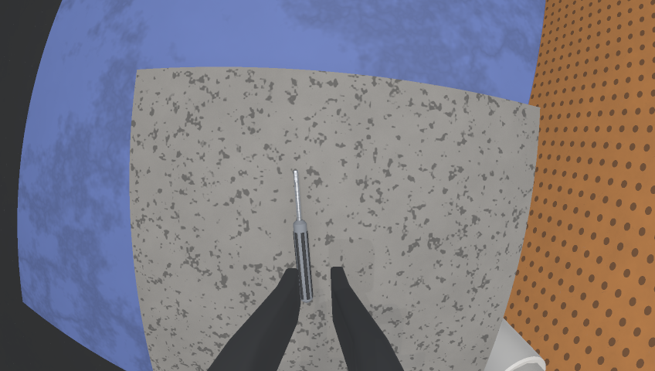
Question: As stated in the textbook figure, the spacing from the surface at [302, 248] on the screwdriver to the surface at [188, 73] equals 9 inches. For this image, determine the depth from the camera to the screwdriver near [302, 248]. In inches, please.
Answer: Depth: 13 inches.

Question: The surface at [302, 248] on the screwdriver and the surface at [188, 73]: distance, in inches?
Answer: 9 inches, going by the figure you gave.

